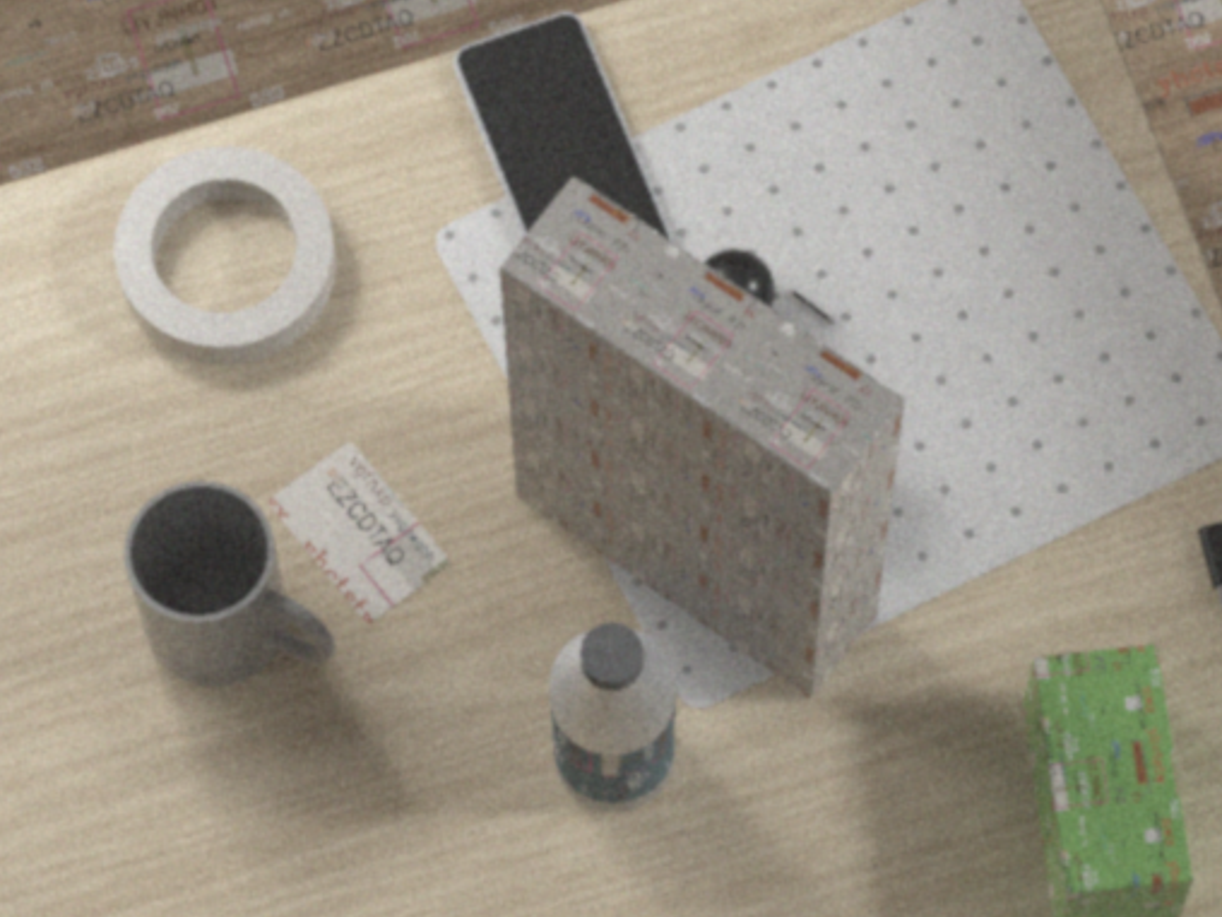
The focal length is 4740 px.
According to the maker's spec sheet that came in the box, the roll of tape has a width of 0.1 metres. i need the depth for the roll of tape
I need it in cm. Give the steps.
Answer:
Actual size = 10.0 cm (your figure)
Endpoints: (116, 256), (333, 256)
Size in pixels = 333 - 116 = 217 px
Depth = focal length × actual size / size in pixels = 4740 × 10.0 / 217 = 218.4 cm
